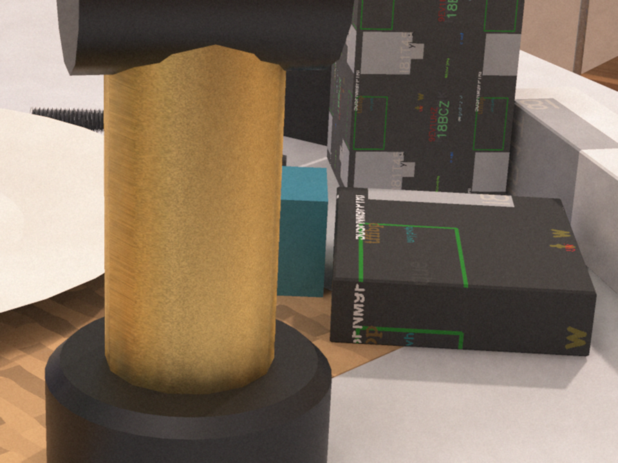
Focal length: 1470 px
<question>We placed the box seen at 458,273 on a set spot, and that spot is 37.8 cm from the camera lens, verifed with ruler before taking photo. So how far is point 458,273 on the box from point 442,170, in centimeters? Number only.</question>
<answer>10.5</answer>
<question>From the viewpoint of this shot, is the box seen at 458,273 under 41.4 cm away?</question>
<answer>yes</answer>
